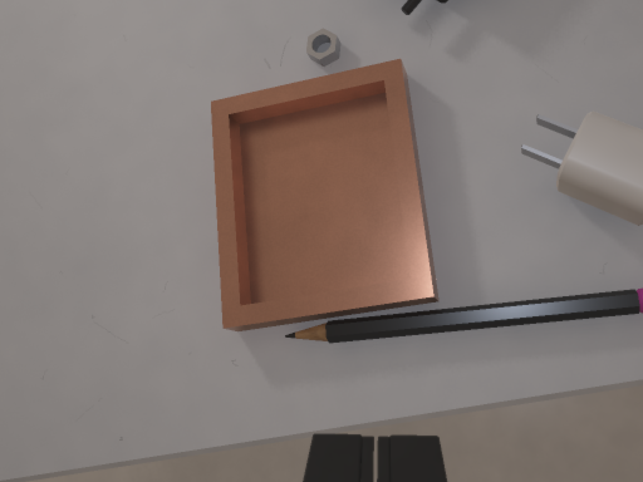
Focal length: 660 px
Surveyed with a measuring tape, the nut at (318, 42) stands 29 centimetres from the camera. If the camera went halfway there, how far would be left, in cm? 14.5 centimetres
